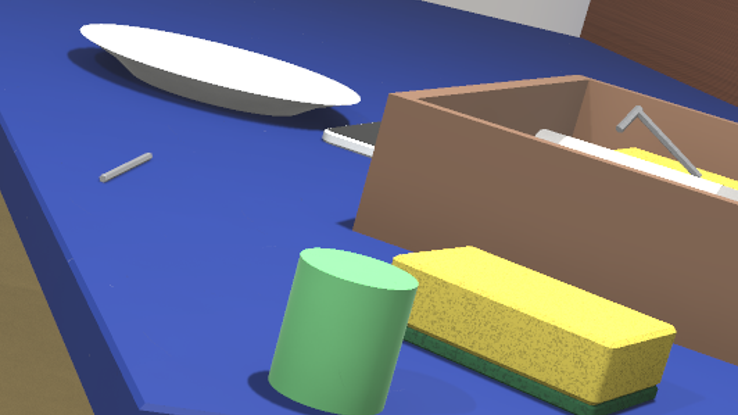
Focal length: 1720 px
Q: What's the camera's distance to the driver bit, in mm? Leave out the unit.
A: 899
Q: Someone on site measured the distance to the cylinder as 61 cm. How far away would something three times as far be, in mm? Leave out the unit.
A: 1830
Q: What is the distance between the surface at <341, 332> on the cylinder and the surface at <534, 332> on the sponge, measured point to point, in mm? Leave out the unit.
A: 118
